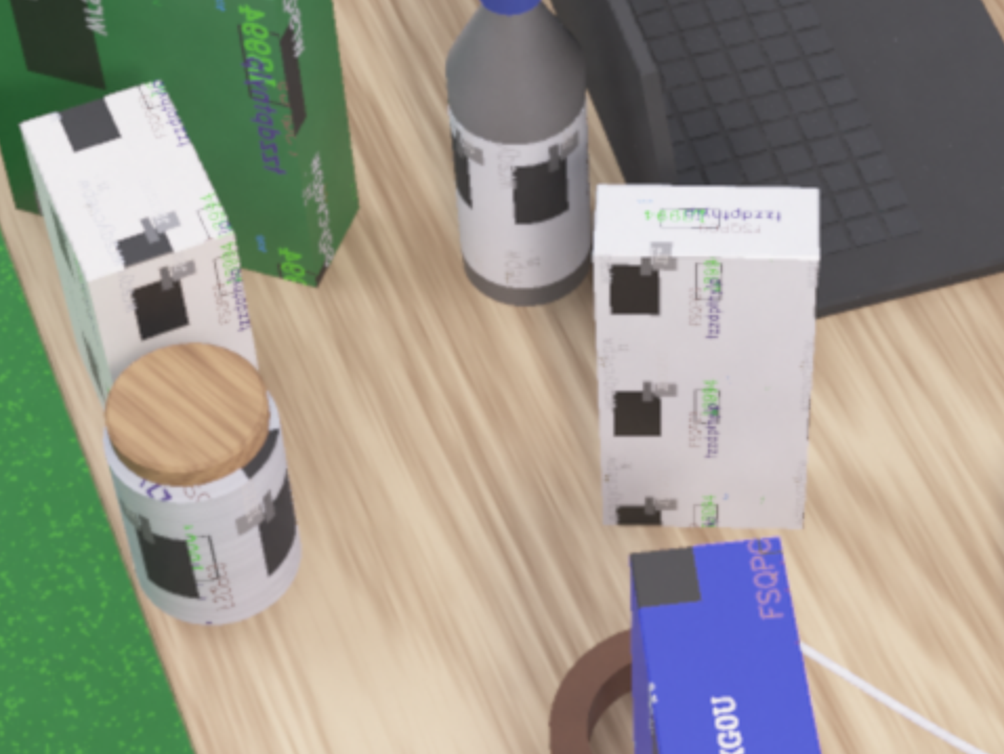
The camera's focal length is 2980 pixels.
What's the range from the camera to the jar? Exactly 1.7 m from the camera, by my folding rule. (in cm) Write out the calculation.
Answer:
Distance from the camera ≈ 170.0 cm, as given
No estimate is needed, so the answer is 170.0 cm.
